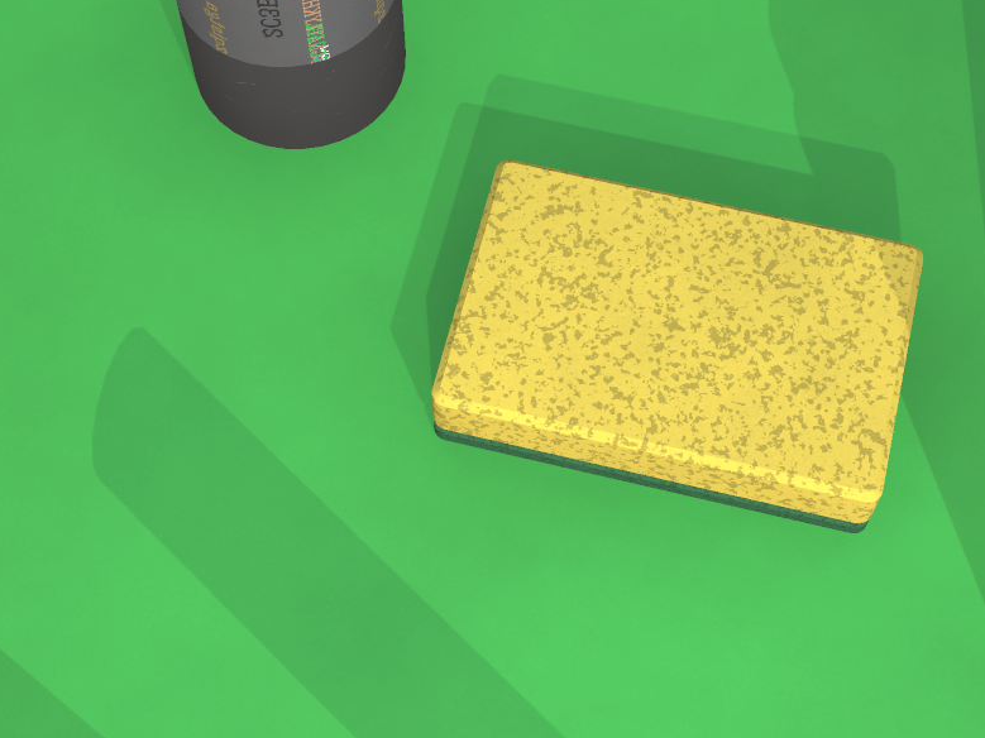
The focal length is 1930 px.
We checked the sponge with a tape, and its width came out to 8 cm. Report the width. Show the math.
Physical span = 8.0 cm (as stated)
There's nothing to calculate: the width is 8.0 cm.
